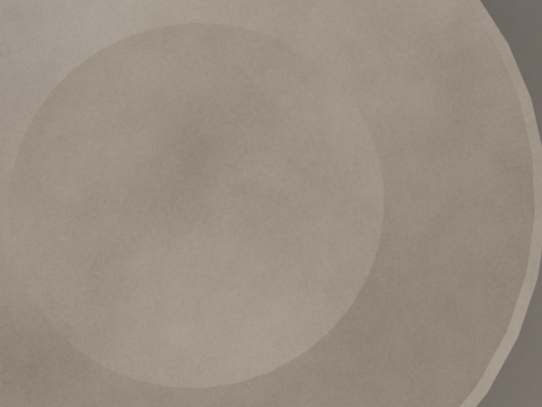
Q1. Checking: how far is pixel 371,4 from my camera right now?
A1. 28.2 centimetres

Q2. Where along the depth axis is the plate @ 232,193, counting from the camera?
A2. 27.9 centimetres

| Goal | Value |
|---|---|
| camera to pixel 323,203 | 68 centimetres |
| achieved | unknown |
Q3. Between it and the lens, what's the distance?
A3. 27.8 centimetres

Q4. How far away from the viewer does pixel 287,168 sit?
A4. 28.1 centimetres

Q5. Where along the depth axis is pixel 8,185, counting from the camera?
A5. 28 centimetres

